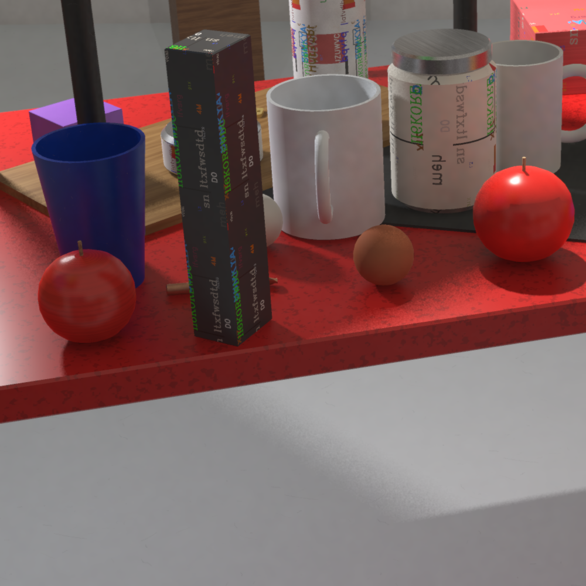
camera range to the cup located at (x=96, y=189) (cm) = 98
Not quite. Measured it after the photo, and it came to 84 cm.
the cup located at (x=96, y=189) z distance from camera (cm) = 84
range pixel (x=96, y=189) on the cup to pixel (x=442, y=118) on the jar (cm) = 23.3
